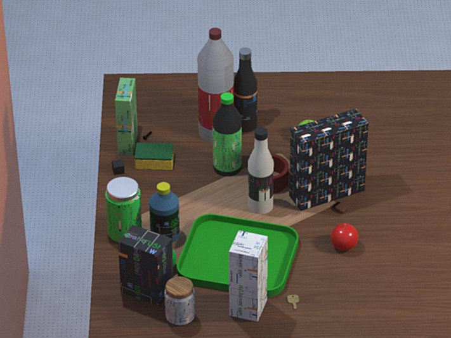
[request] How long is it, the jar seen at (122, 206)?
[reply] 13 centimeters
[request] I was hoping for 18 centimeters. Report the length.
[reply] 13 centimeters
